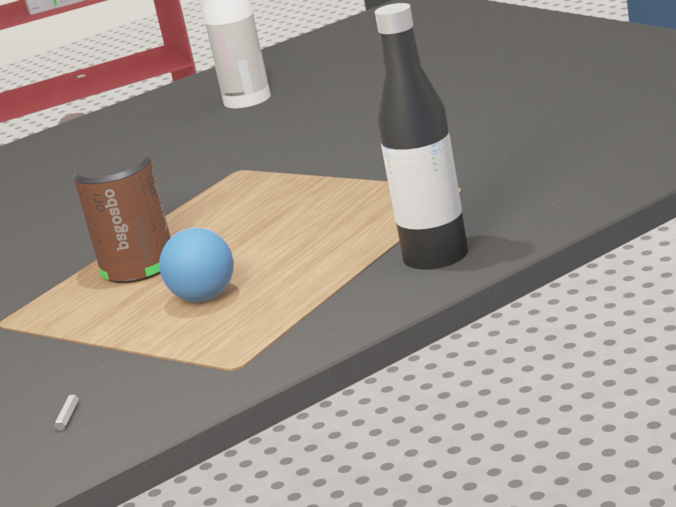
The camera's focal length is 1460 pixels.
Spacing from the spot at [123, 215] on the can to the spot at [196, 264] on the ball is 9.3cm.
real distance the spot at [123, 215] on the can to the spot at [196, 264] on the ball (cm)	9.3
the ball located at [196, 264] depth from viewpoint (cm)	102.4
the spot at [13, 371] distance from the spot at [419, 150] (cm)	32
